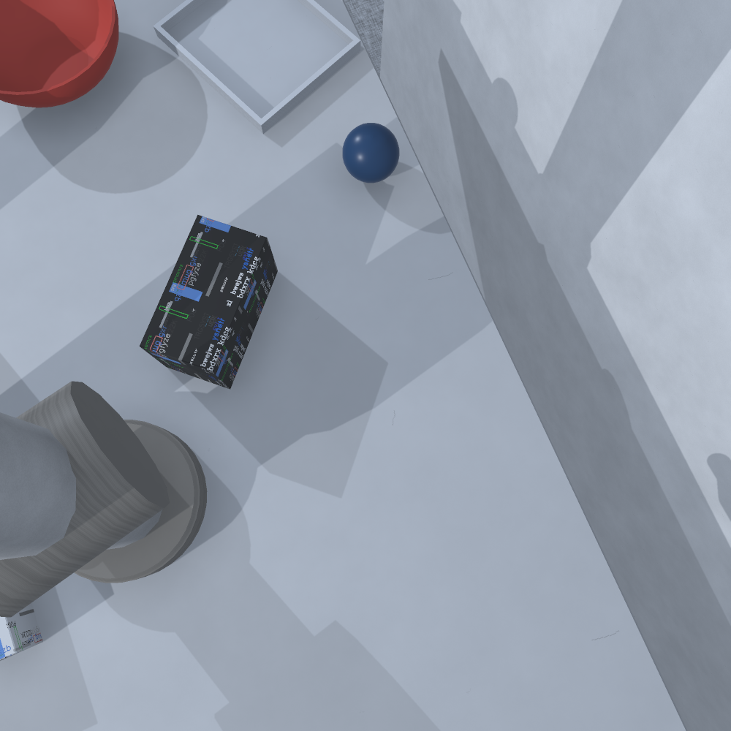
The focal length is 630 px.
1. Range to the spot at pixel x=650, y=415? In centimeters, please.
The spot at pixel x=650, y=415 sits about 71.1 cm away.
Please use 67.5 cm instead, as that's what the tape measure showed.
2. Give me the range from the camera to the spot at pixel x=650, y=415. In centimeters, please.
67.5 cm, as you mentioned.
